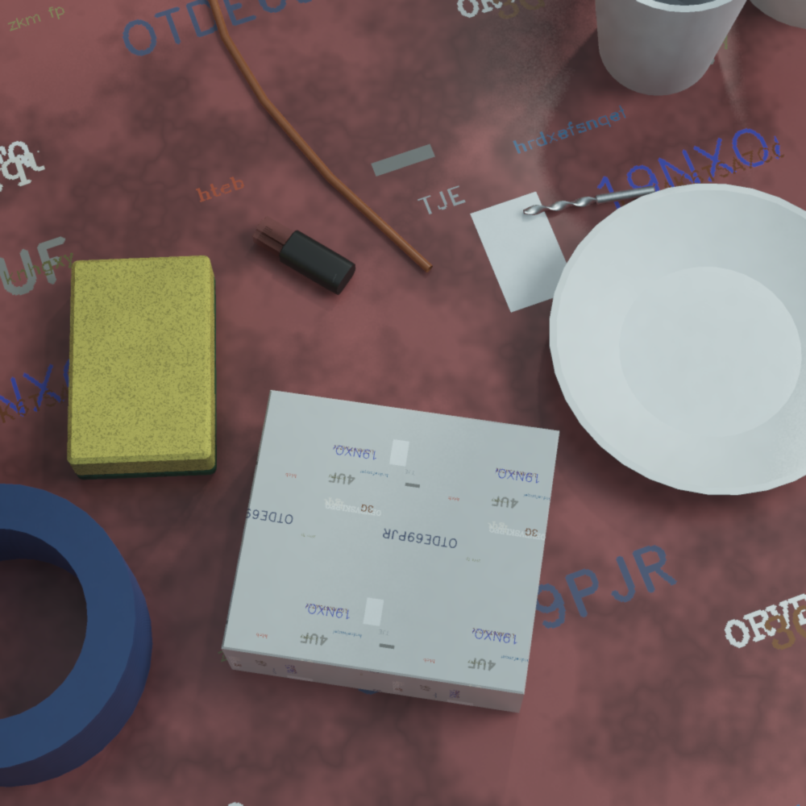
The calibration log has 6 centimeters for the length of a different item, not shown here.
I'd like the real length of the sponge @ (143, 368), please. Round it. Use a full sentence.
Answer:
The true length of the sponge @ (143, 368), not its pixel size, is 9 centimeters.
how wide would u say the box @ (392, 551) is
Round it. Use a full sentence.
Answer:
Measured across, the box @ (392, 551) comes to 12 centimeters.
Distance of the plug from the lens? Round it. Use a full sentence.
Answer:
The camera depth at the plug is 82 centimeters.
